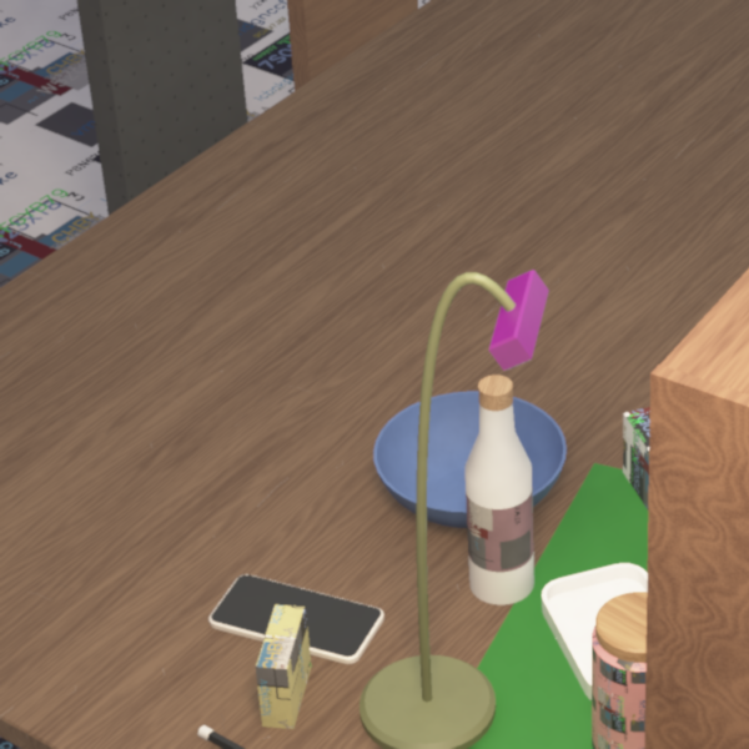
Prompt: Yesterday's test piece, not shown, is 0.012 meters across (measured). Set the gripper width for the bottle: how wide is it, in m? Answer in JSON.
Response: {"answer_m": 0.06}

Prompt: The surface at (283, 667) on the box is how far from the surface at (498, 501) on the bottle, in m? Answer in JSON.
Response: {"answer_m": 0.24}

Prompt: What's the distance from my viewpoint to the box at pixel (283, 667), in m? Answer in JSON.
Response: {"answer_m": 2.02}

